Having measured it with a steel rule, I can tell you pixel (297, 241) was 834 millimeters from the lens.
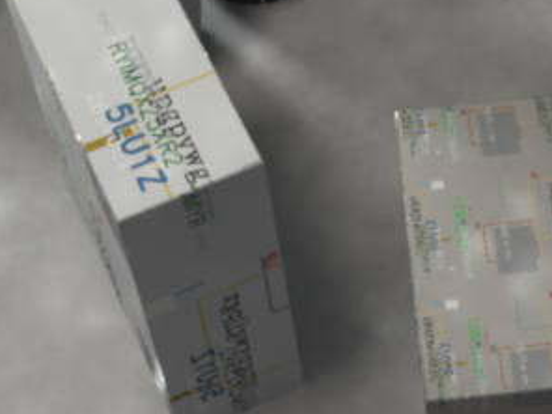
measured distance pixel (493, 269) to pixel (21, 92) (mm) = 239
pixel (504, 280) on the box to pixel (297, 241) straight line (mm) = 108
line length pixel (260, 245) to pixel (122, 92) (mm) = 71
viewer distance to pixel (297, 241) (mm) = 834
